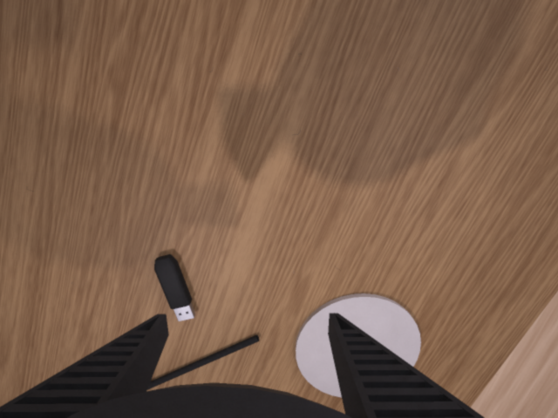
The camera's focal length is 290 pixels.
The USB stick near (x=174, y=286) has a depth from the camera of 20 centimetres.
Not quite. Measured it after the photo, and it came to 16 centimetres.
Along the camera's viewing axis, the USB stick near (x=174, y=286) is 16 centimetres out.
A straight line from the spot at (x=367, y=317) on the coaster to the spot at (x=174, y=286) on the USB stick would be 11 centimetres long.
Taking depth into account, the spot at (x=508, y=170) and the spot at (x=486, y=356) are 12 centimetres apart.
